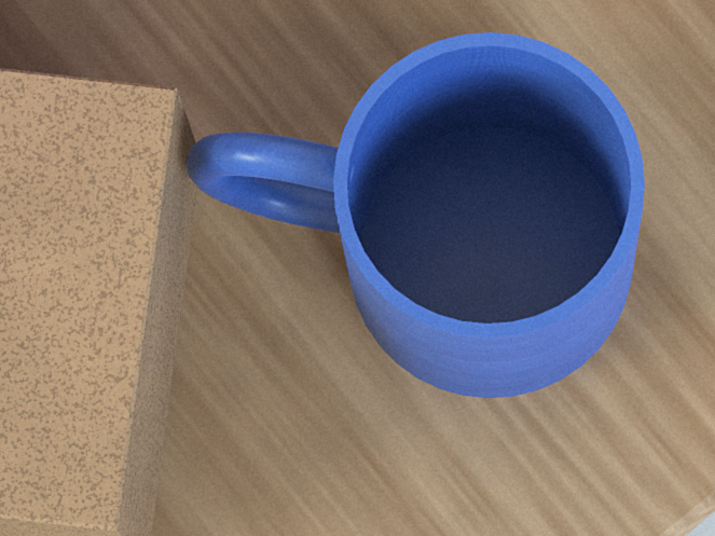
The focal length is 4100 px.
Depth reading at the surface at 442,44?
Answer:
906 millimetres
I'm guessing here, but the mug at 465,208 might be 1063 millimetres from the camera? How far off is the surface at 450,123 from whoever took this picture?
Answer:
975 millimetres
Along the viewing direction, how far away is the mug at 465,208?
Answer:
982 millimetres
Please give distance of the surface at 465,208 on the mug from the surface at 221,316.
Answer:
64 millimetres
